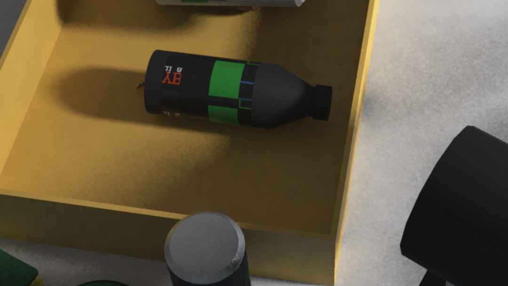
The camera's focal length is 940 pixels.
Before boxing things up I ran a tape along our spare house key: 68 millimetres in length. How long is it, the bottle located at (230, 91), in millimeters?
158
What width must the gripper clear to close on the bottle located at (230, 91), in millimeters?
55
